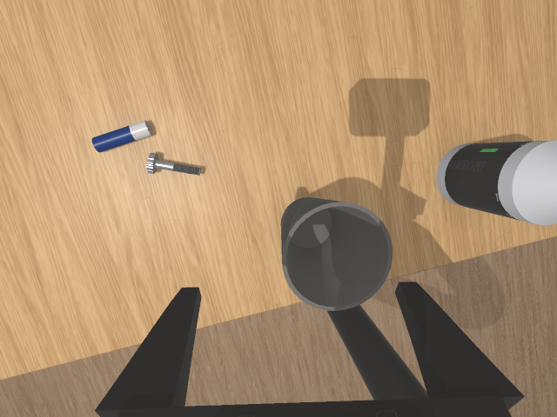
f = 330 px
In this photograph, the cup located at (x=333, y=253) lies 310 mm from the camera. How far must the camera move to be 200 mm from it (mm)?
110 mm
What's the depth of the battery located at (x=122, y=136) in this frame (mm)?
approx. 292 mm
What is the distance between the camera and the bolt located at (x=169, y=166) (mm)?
approx. 302 mm
